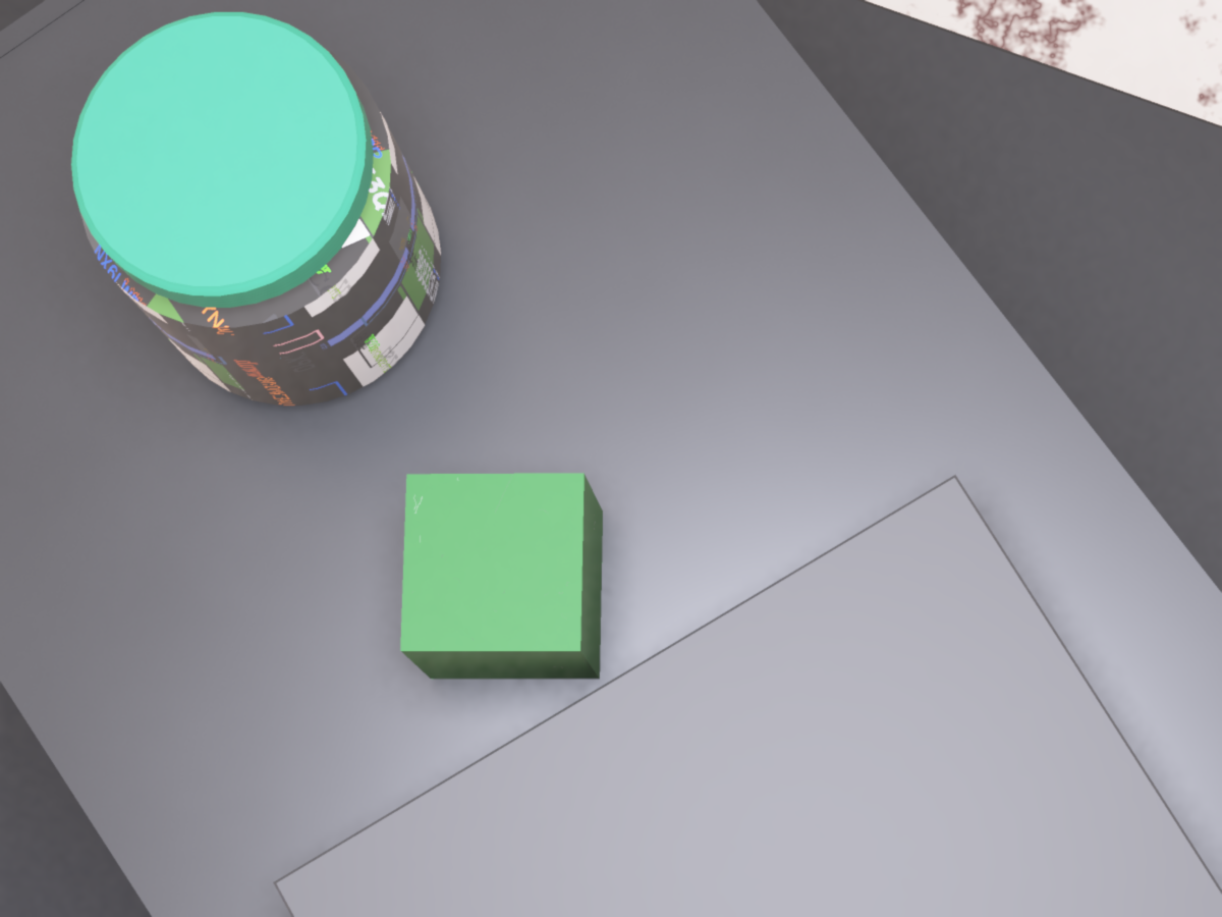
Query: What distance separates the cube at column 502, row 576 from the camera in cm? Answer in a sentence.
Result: I'd estimate 77.3 centimetres.
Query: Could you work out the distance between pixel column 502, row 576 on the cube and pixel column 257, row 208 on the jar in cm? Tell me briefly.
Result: Somewhere around 12.2 centimetres.
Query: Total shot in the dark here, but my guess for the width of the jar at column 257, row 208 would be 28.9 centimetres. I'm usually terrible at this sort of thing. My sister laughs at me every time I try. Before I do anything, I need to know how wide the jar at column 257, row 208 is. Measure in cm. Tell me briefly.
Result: Something like 8.4 centimetres.
